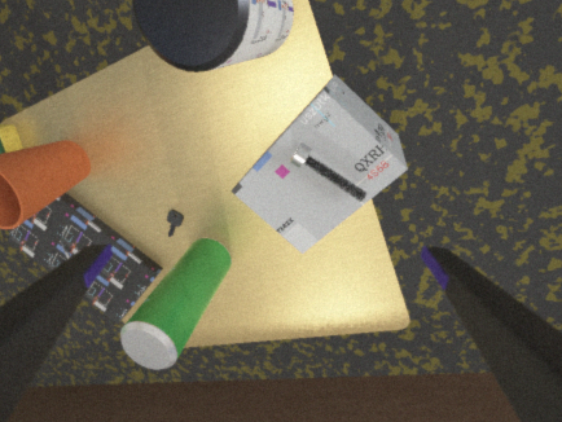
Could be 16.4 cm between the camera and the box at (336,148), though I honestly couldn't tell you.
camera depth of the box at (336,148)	22 cm
